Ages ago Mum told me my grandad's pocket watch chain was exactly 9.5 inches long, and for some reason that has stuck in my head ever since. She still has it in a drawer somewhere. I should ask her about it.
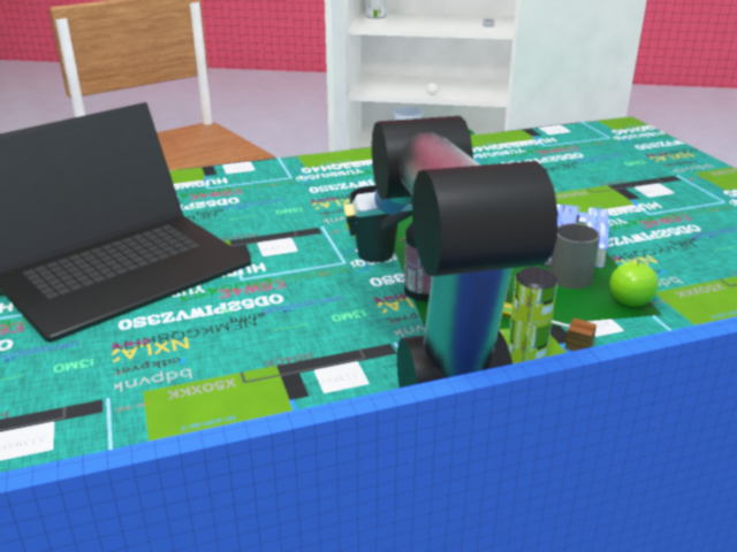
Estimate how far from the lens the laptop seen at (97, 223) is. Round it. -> 52 inches
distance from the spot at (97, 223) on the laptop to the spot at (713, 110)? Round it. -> 140 inches
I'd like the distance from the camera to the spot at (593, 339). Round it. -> 42 inches
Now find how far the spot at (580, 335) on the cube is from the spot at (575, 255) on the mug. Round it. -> 7 inches
